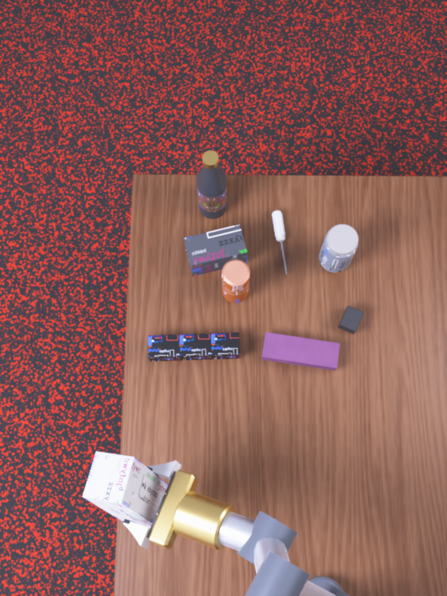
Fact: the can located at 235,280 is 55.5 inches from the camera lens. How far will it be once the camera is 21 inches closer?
34.5 inches
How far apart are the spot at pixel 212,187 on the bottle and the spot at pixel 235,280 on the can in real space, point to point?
approximately 7.3 inches
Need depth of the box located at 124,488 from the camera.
approximately 44.4 inches
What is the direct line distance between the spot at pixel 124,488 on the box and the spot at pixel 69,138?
approximately 61.5 inches
